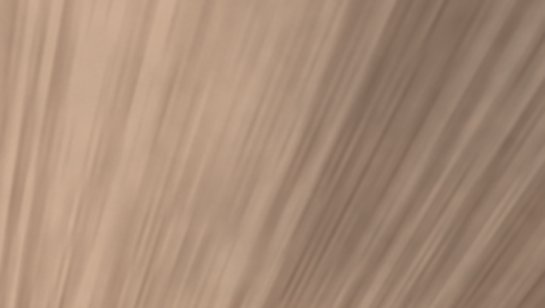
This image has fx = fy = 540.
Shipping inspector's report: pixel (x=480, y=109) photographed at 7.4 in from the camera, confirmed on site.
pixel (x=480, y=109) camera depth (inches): 7.4
